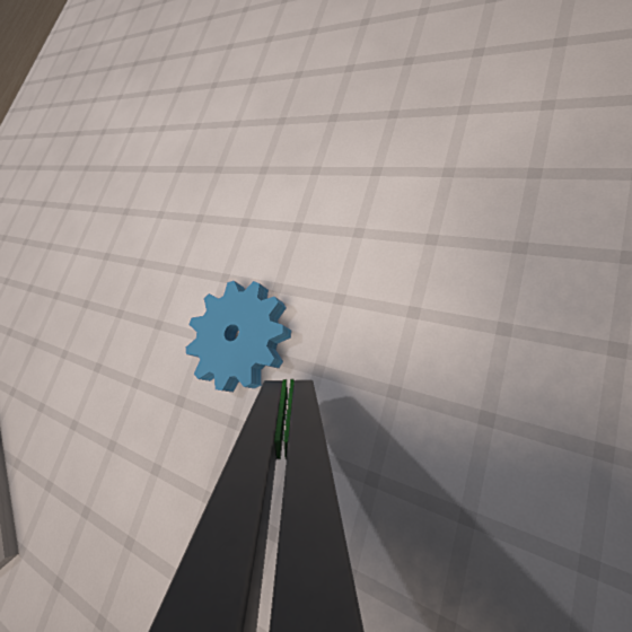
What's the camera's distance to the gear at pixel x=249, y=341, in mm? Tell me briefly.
Approximately 140 mm.
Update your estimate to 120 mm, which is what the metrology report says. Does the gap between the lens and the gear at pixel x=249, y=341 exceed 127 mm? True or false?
False
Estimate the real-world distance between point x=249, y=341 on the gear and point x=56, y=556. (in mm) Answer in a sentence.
I get 115 mm.
